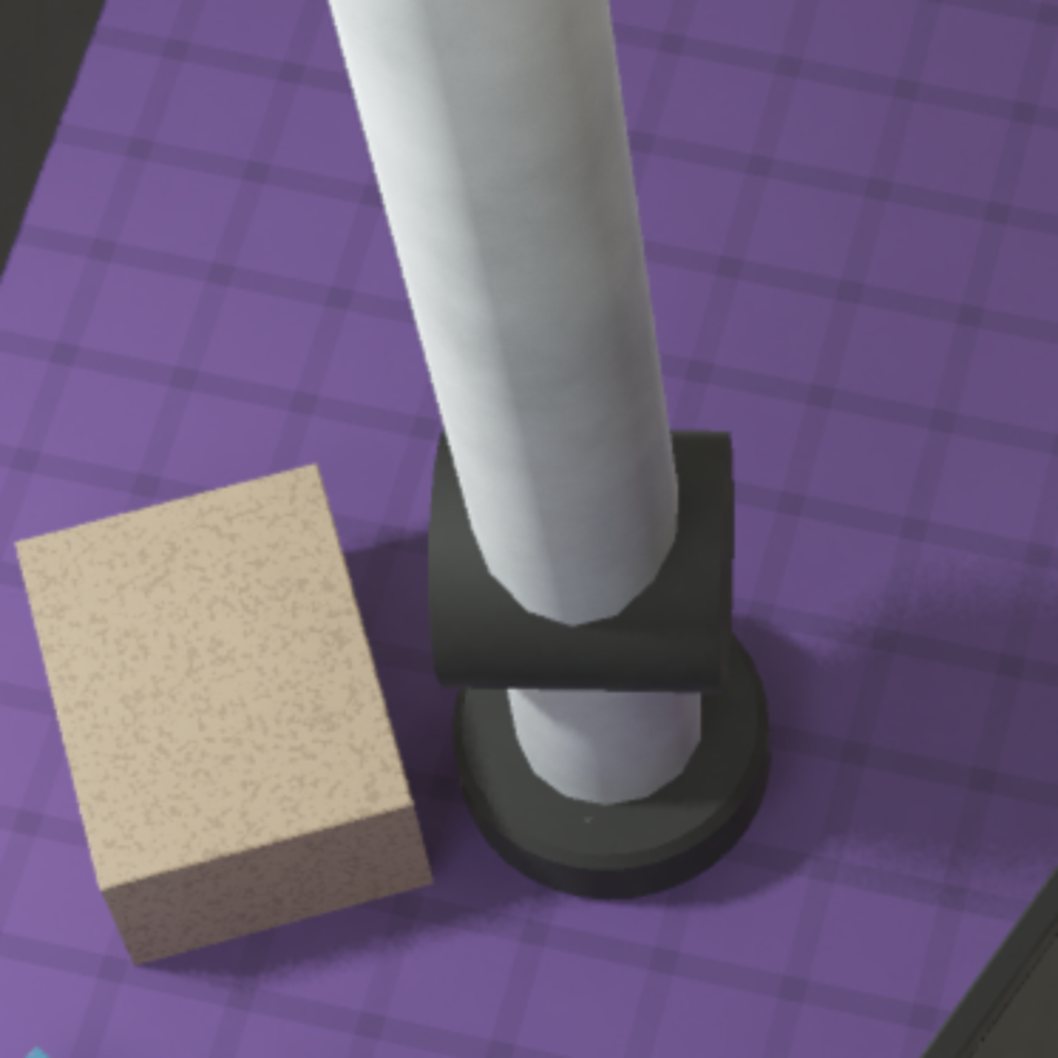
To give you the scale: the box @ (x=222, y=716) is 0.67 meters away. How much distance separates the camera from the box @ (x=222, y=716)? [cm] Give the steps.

Distance from the camera = 67.0 cm (your figure)
There's nothing to calculate: the depth is 67.0 cm.
